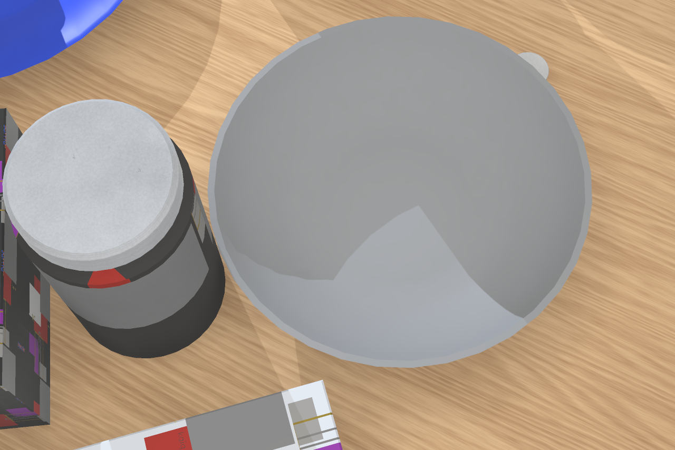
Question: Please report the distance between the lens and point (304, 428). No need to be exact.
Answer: Approximately 18 inches

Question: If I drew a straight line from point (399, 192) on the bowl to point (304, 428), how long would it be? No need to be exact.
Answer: Approximately 5 inches

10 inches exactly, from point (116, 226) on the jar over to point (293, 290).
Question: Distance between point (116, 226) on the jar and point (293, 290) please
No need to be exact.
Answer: 10 inches

